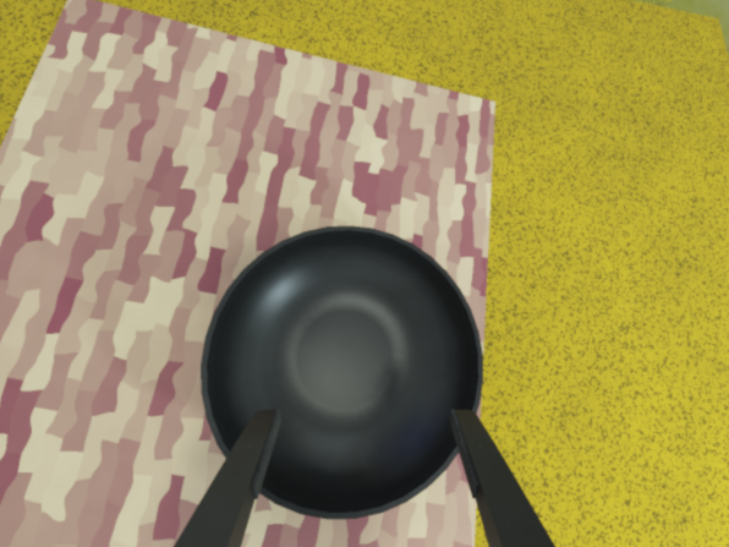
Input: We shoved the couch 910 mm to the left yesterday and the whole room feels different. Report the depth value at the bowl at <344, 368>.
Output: roughly 220 mm
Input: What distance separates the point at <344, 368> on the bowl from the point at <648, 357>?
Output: roughly 242 mm
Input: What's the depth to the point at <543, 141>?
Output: roughly 295 mm
